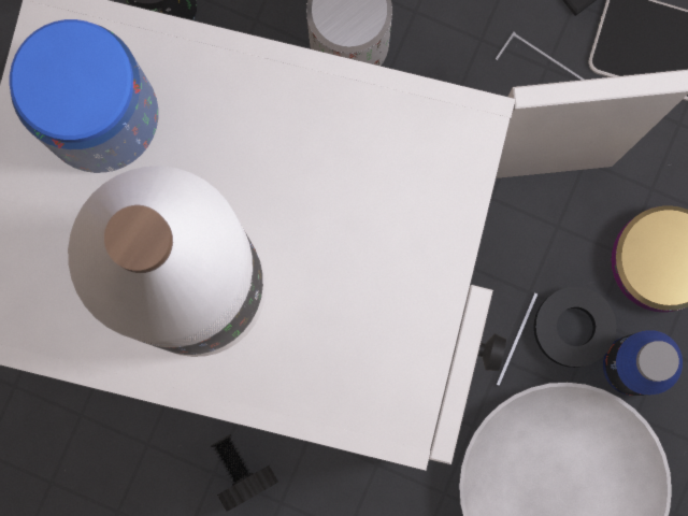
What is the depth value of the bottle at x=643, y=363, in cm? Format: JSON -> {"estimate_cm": 133.5}
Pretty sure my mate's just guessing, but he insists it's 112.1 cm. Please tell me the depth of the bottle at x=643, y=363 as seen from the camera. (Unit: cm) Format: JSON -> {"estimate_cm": 133.5}
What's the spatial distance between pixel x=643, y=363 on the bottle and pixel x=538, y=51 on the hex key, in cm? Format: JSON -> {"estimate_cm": 29.7}
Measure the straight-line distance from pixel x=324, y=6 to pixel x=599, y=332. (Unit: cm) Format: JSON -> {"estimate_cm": 34.7}
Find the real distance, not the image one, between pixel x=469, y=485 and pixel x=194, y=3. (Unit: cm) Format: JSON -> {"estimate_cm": 45.1}
